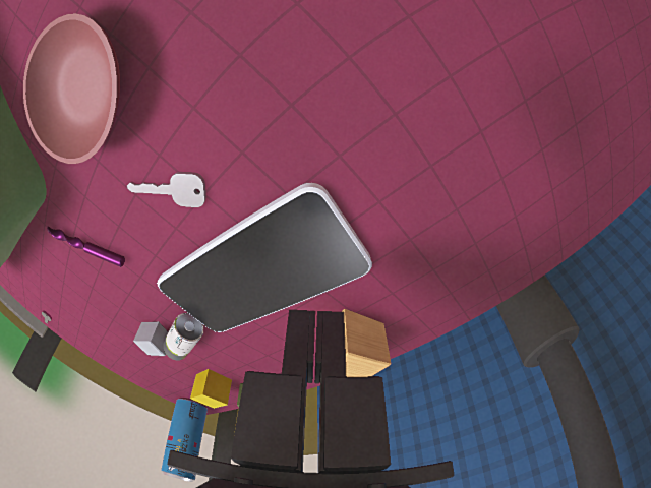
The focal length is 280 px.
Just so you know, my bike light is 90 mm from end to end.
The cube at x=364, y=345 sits 186 mm from the camera.
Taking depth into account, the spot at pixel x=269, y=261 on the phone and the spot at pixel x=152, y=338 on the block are 148 mm apart.
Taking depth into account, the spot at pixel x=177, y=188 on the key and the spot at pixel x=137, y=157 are 32 mm apart.
